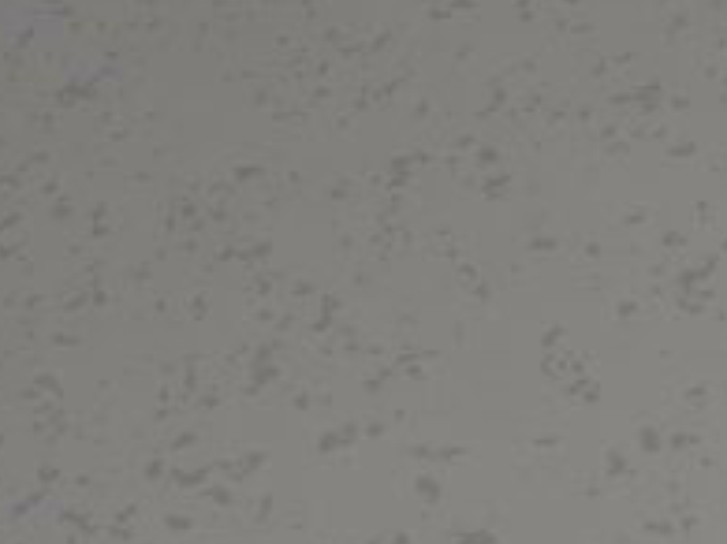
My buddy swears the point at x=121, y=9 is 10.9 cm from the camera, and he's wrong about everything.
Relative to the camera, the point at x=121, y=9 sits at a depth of 28.5 cm.
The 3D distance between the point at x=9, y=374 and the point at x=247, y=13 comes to 7.7 cm.
